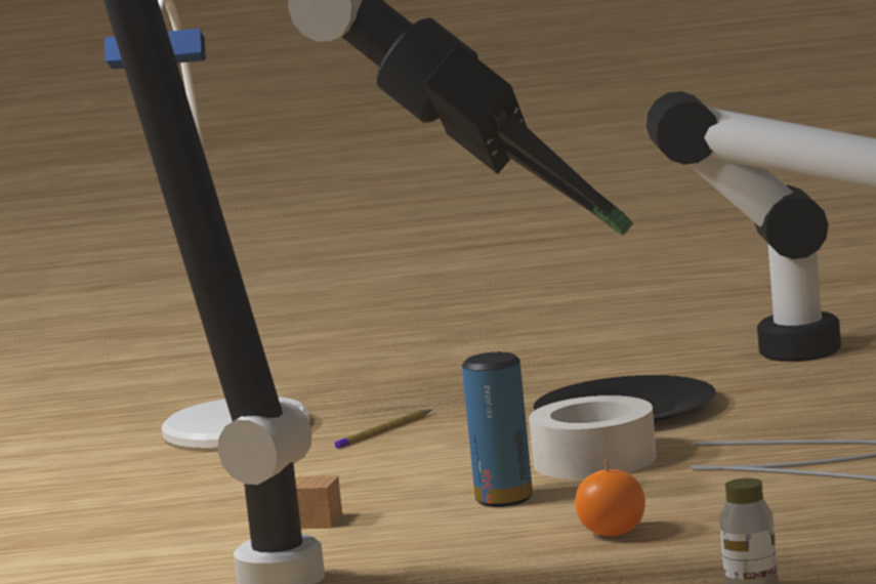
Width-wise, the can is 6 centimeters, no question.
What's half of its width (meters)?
0.03
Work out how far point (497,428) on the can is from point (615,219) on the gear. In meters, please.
0.5
